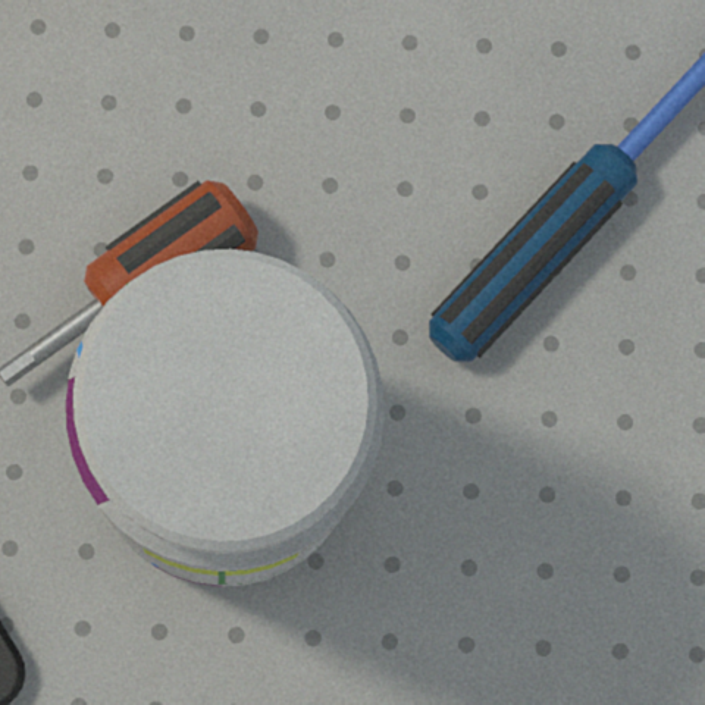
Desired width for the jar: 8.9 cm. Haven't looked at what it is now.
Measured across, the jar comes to 6.9 cm.
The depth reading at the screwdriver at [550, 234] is 64.5 cm.
